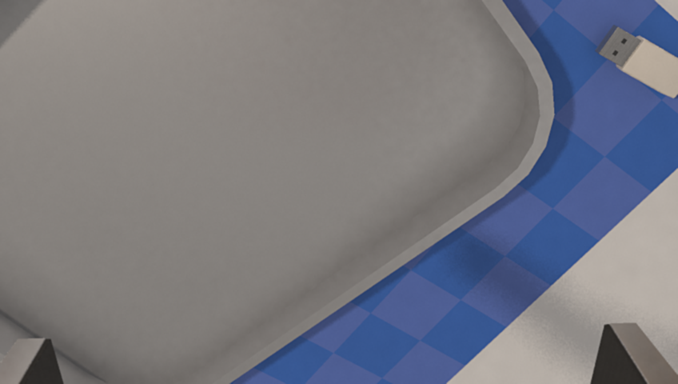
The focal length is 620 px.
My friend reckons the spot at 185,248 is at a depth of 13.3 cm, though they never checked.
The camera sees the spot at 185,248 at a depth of 28.8 cm.
